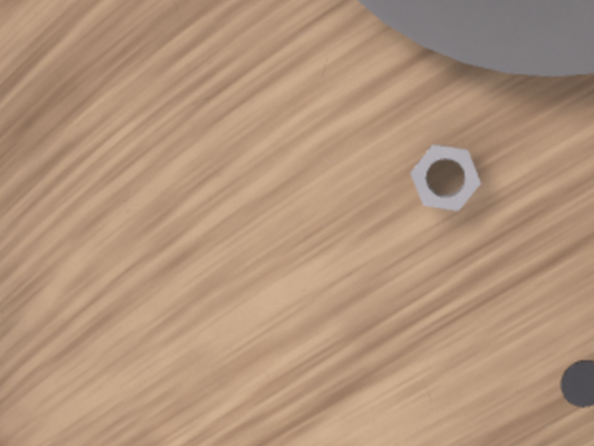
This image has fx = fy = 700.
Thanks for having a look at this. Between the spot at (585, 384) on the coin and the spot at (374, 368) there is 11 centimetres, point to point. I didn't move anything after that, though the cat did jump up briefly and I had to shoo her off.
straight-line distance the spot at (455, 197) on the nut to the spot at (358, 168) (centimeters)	5
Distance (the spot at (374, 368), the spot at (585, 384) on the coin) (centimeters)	11
